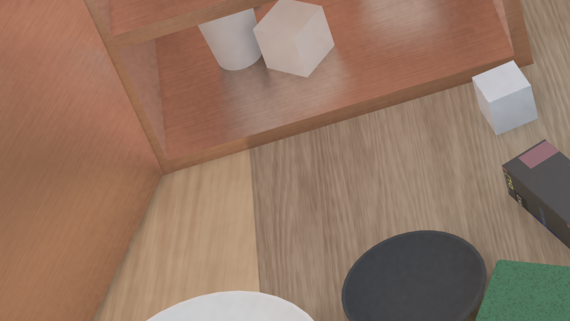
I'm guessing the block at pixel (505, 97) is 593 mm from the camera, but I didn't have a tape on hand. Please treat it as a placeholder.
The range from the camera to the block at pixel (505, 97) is 1326 mm.
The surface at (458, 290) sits 1224 mm from the camera.
